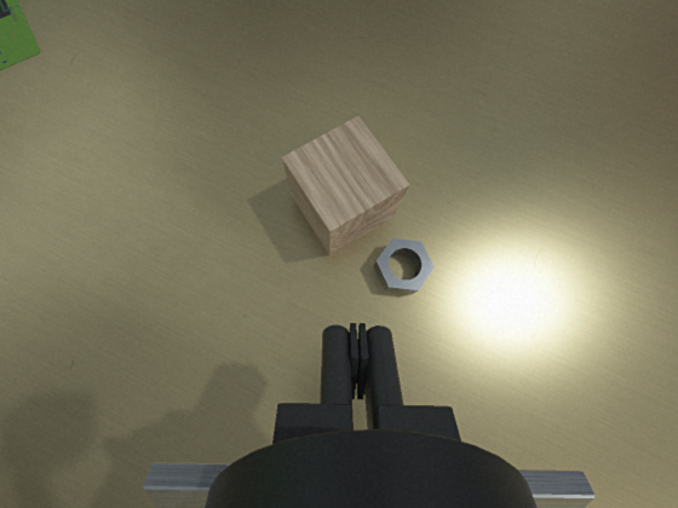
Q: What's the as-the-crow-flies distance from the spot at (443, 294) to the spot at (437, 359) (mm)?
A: Approximately 42 millimeters.
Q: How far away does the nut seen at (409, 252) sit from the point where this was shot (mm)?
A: Approximately 244 millimeters.
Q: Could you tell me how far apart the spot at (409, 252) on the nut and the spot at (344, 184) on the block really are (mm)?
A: Approximately 68 millimeters.
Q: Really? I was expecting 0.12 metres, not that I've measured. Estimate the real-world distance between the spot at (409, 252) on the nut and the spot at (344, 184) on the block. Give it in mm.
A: Approximately 68 millimeters.
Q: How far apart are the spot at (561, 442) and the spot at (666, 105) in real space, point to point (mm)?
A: Approximately 264 millimeters.
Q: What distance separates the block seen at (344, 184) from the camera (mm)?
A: Approximately 208 millimeters.
